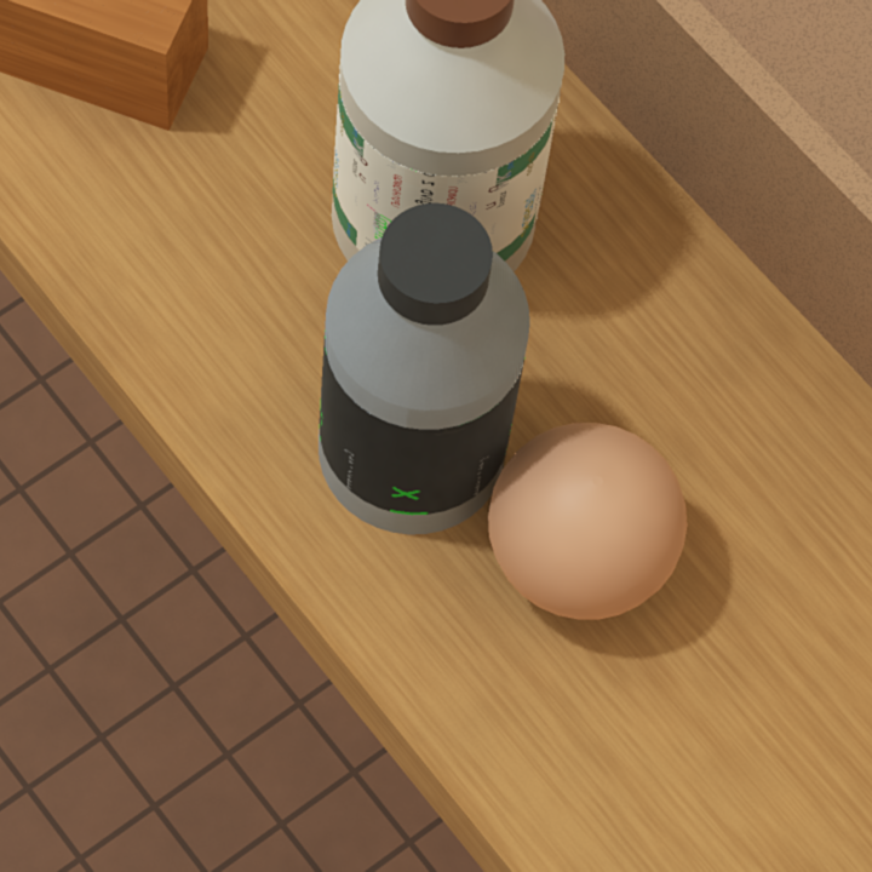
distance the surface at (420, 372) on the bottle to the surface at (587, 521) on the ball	7 centimetres
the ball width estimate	6 centimetres
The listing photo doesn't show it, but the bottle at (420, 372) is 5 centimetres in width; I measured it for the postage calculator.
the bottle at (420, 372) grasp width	5 centimetres
